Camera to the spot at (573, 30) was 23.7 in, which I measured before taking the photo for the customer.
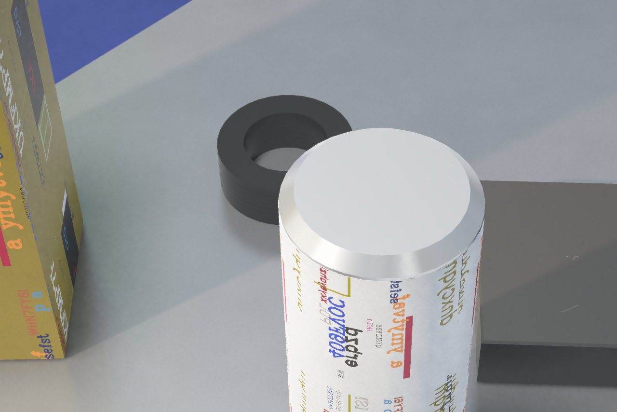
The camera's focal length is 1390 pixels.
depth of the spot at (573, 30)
Using the given value, 23.7 in.
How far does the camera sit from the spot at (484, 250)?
Depth: 19.2 in.
